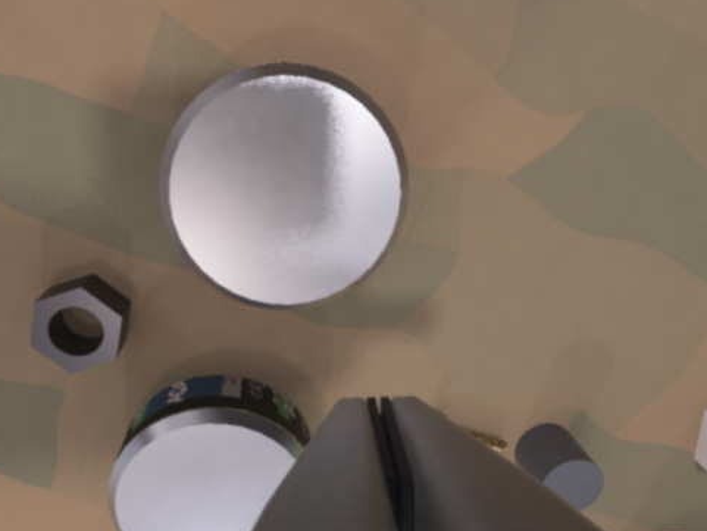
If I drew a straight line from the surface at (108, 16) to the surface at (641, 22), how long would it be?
~19.7 centimeters
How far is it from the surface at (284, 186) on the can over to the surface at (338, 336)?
~8.4 centimeters
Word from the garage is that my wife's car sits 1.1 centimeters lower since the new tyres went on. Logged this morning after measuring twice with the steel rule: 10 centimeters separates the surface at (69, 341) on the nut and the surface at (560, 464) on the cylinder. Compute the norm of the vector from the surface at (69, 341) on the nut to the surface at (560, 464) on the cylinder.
10 centimeters
